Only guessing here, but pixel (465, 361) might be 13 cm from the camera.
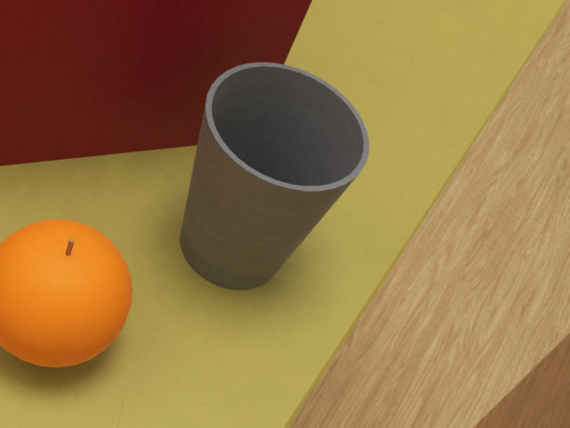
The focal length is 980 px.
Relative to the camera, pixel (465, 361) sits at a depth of 155.9 cm.
